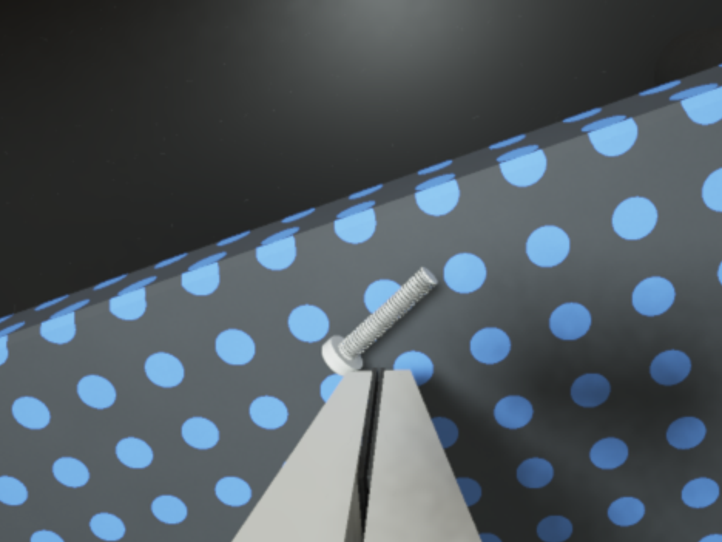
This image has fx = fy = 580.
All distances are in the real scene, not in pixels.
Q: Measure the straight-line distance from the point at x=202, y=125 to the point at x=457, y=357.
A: Close to 68.7 cm.
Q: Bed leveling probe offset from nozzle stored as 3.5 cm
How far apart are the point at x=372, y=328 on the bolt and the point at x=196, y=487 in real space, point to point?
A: Straight line: 6.9 cm.
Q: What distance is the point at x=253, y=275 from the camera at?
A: Approximately 13.2 cm.
